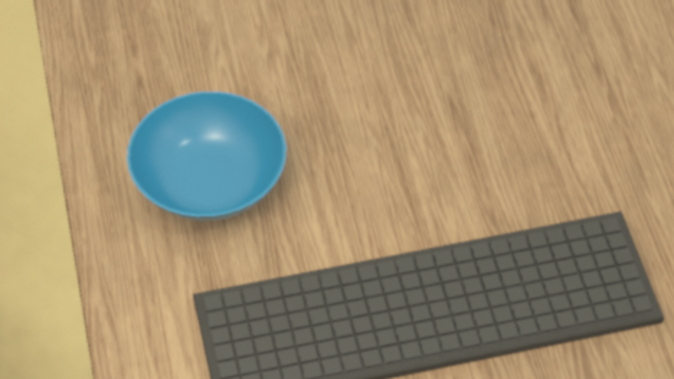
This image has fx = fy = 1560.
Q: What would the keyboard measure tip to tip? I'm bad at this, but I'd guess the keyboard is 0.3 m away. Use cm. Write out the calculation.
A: Distance: about 149.4 cm
Endpoints: (205, 353), (643, 266)
Size in pixels = sqrt((643 - 205)^2 + (353 - 266)^2) = 447 px
Actual size = distance * size in pixels / focal length = 149.4 * 447 / 1560 = 42.8 cm
